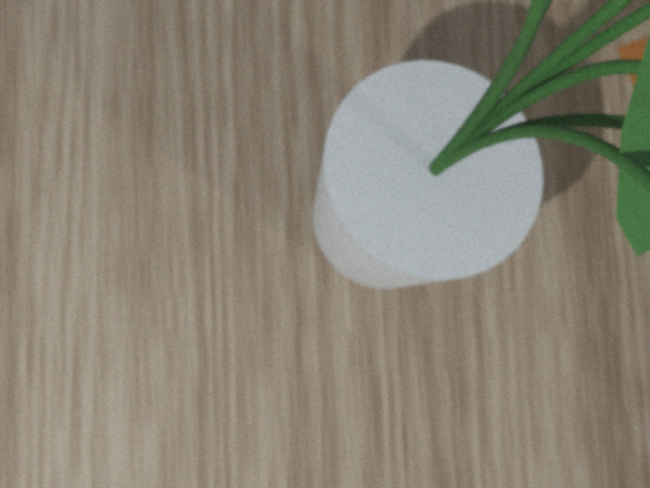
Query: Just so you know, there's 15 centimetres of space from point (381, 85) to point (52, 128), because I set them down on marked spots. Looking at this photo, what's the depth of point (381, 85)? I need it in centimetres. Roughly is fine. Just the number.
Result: 59
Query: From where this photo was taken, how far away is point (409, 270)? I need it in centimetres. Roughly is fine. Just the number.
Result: 58
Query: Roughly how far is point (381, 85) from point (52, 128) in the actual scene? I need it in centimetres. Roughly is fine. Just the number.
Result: 15
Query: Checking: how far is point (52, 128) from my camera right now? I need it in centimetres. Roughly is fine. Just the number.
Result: 64
